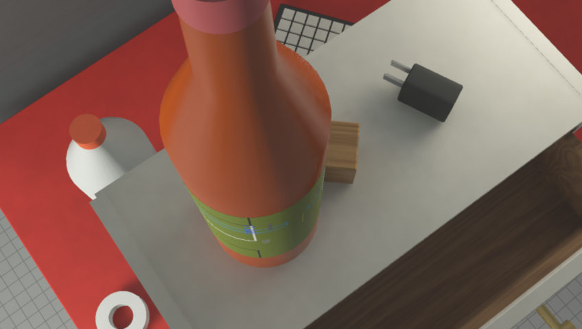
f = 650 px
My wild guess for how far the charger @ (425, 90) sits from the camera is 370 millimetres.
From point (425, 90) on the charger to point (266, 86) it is 252 millimetres.
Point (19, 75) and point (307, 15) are 438 millimetres apart.
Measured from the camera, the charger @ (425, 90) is 463 millimetres away.
